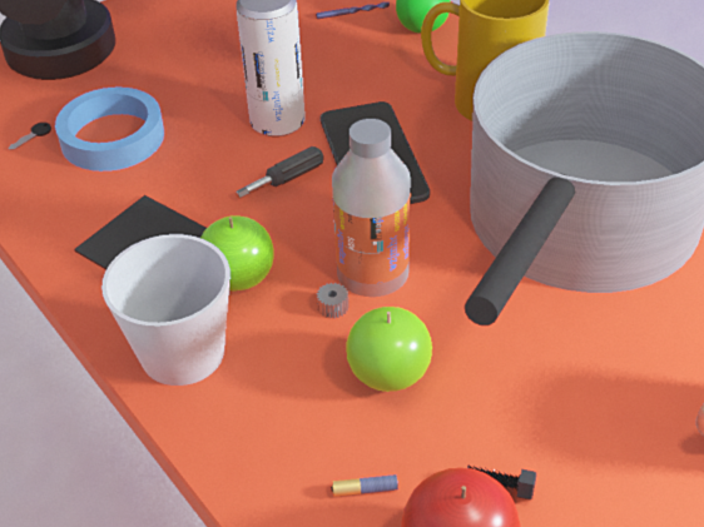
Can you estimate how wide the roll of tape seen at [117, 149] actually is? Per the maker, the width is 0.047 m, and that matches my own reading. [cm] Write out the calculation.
Actual size = 4.7 cm (from the question)
Answer: 4.7 cm
